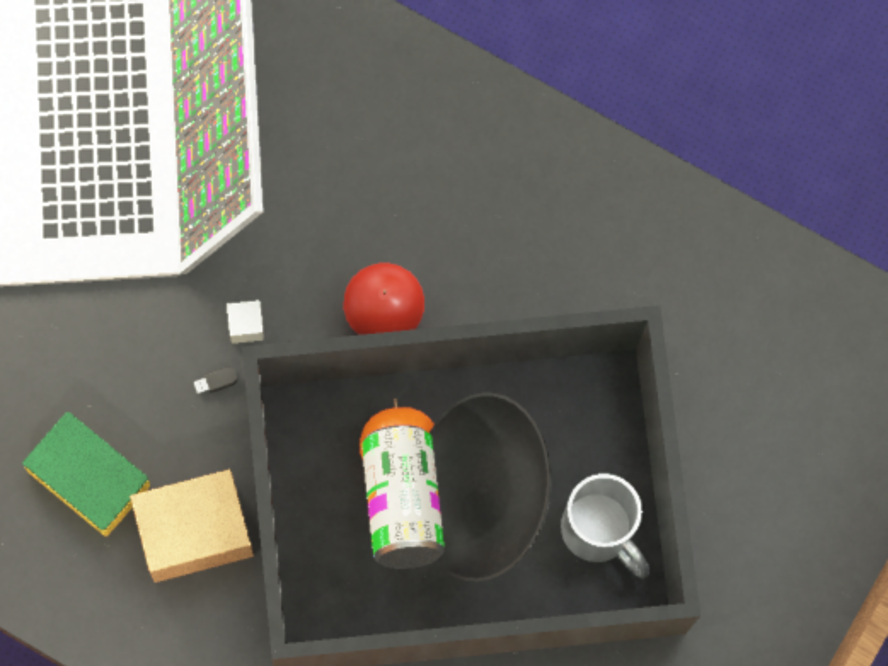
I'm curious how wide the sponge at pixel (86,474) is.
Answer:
~0.07 meters
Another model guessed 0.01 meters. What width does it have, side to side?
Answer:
~0.07 meters
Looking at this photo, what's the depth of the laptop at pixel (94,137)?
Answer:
~2.78 meters
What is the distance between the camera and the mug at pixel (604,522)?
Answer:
~2.7 meters
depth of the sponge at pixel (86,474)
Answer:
~2.68 meters
